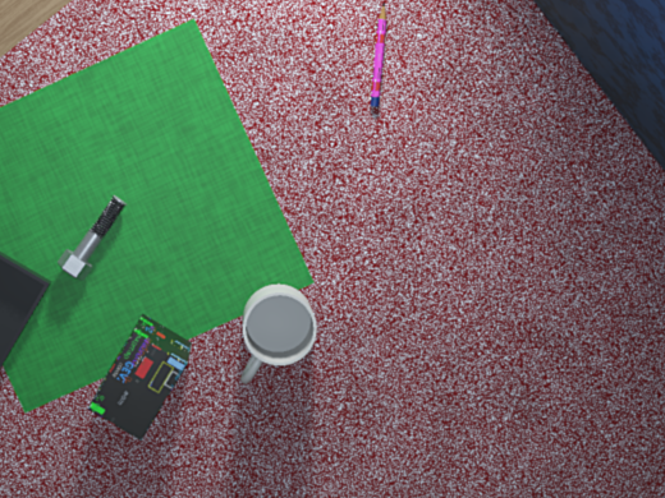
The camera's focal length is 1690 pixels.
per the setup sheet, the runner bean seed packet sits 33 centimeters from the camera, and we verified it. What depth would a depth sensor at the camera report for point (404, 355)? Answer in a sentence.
The range from the camera to point (404, 355) is 192 centimeters.

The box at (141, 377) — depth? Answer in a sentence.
The camera sees the box at (141, 377) at a depth of 174 centimeters.

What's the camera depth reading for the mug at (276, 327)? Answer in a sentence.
The distance between the lens and the mug at (276, 327) is 191 centimeters.

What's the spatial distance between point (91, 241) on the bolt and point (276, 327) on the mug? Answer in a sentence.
Measured in 3D, the distance from point (91, 241) on the bolt to point (276, 327) on the mug is 23 centimeters.

